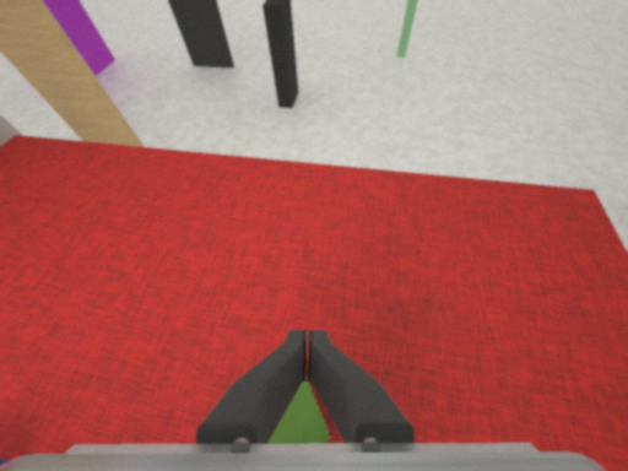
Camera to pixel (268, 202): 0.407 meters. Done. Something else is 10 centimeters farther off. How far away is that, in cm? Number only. 50.7
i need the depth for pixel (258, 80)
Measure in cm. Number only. 185
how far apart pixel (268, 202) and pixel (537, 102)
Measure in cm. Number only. 199.1
